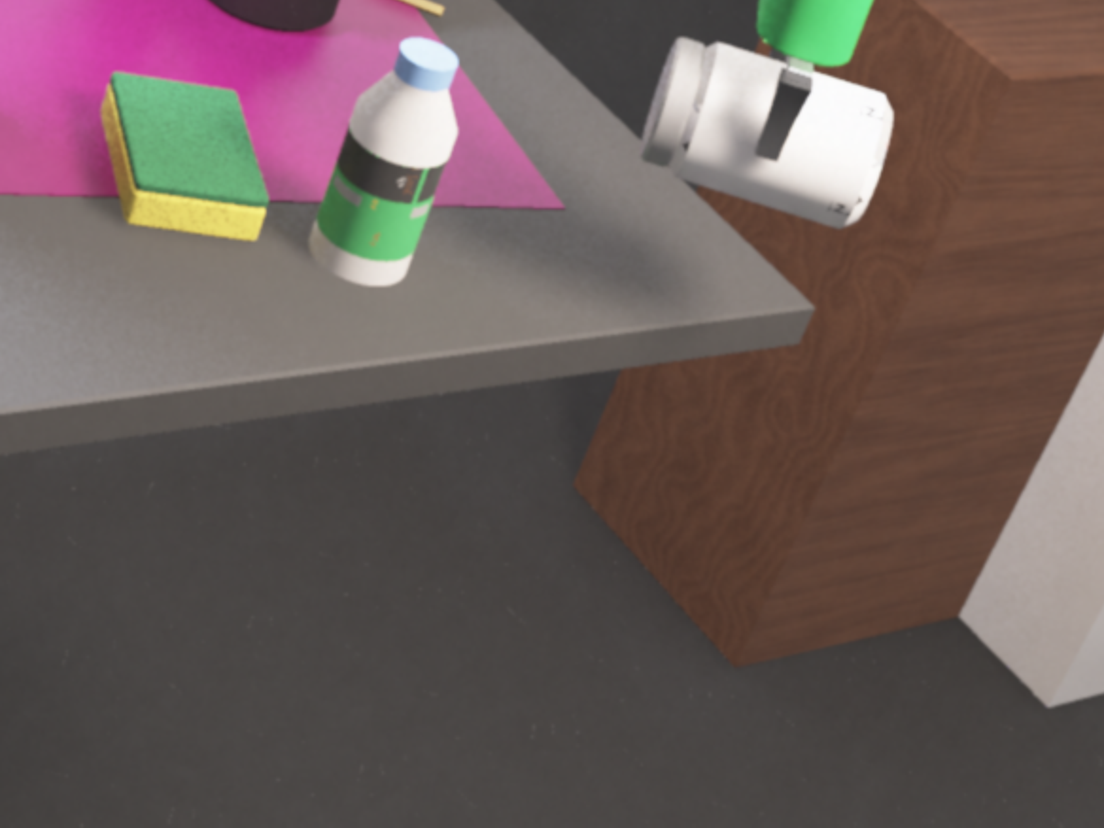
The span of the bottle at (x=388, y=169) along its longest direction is 0.4 feet.
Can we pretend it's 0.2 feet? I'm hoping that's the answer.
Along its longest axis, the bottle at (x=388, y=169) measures 0.4 feet.
